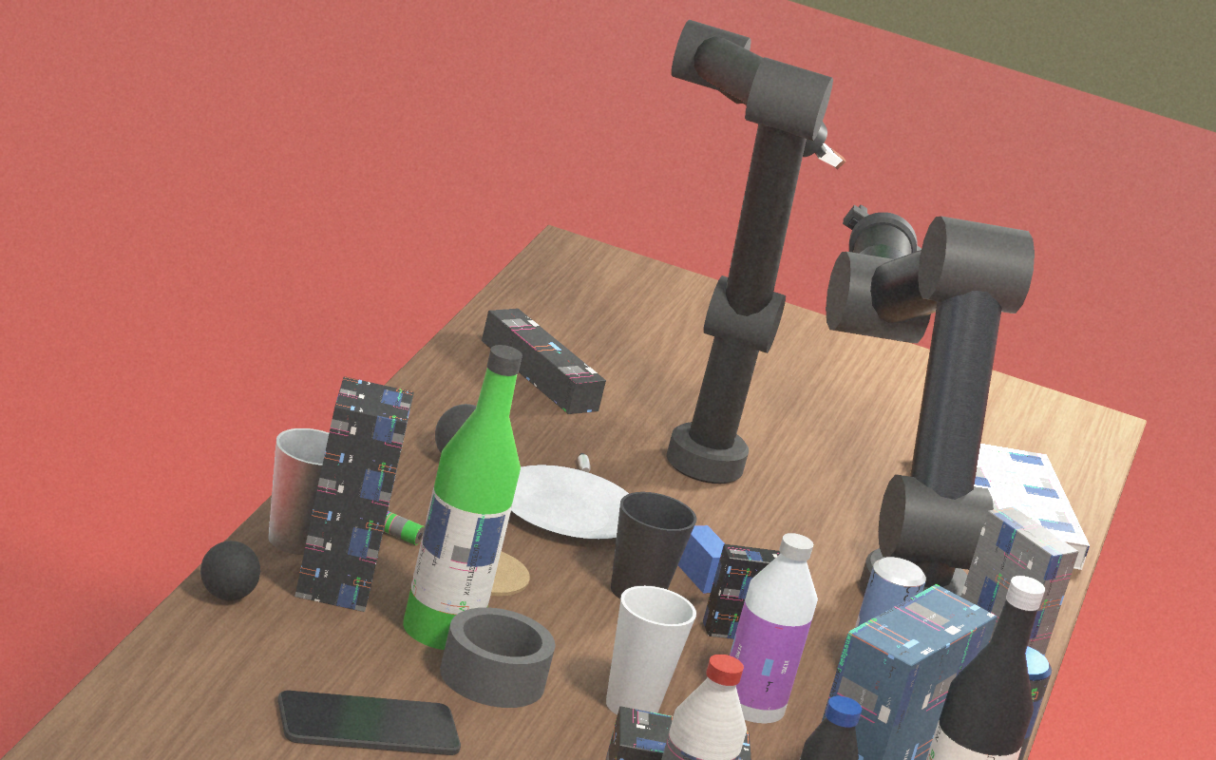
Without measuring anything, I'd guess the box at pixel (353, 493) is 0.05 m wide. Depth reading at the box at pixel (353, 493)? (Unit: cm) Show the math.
Actual size ≈ 6.7 cm
Endpoints: (319, 486), (388, 501)
Size in the image = √((388 - 319)² + (501 - 486)²) = 71 px
Focal length ≈ 3050 px
Distance from the camera = focal length × actual size / size in the image = 3050 × 6.7 / 71 = 287.8 cm
